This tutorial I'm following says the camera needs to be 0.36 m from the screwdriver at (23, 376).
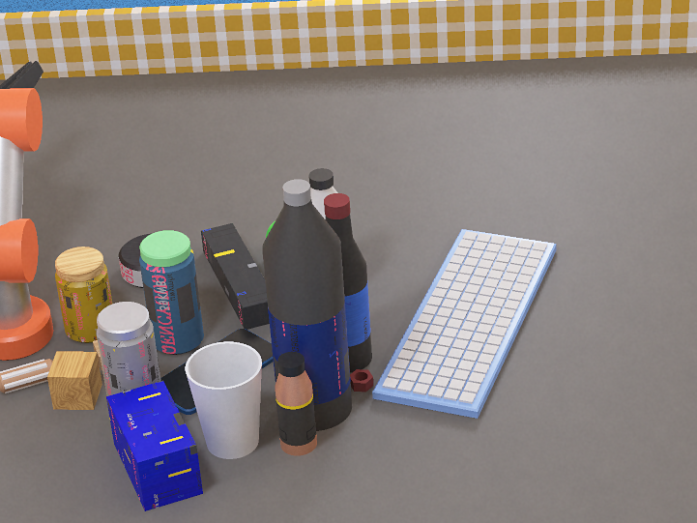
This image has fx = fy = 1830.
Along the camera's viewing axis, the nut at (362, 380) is 2.21 m out.
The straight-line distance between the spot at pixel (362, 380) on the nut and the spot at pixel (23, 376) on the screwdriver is 0.41 m.
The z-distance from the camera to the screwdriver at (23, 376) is 2.22 m.
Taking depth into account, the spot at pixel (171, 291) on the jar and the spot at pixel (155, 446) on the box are 0.26 m apart.
